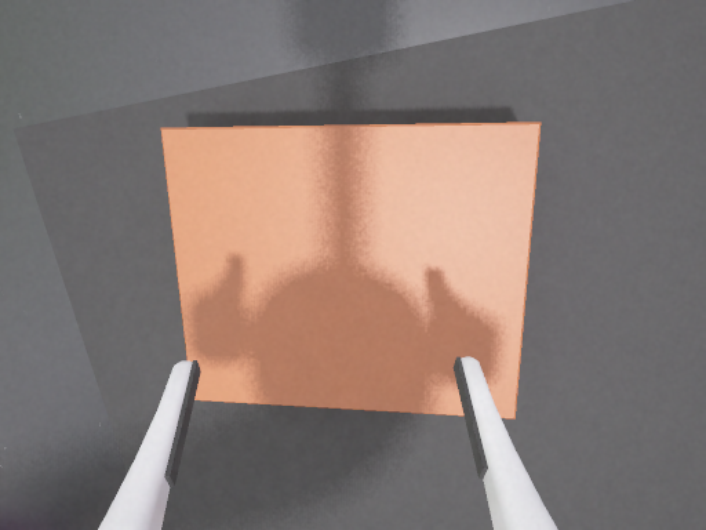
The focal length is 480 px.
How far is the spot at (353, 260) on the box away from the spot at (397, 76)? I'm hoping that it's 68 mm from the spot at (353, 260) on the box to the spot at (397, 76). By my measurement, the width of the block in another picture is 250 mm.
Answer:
80 mm.
